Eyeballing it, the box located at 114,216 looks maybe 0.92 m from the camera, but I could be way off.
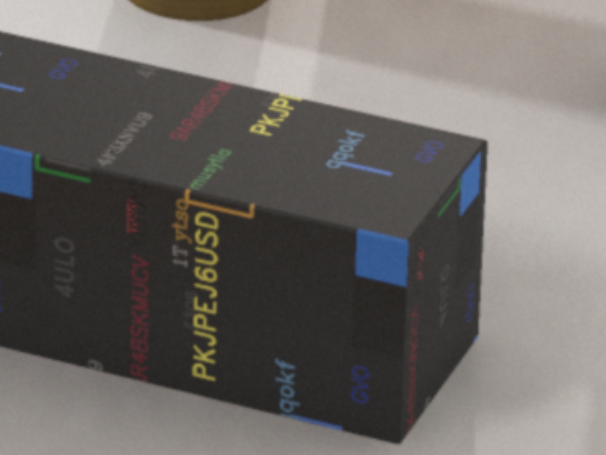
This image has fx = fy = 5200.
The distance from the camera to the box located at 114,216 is 1.43 m.
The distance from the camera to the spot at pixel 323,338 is 1.42 m.
